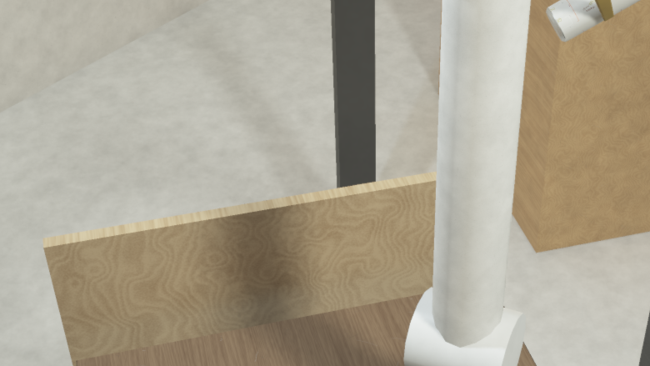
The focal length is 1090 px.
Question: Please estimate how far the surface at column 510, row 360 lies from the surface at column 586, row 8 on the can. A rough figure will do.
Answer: 52 centimetres.

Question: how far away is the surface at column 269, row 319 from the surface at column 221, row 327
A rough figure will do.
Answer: 7 centimetres.

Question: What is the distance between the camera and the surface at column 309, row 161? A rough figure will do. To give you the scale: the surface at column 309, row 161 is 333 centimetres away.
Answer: 333 centimetres.

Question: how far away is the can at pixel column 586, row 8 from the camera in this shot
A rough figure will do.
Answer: 145 centimetres.

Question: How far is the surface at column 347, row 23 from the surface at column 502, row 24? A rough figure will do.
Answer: 157 centimetres.

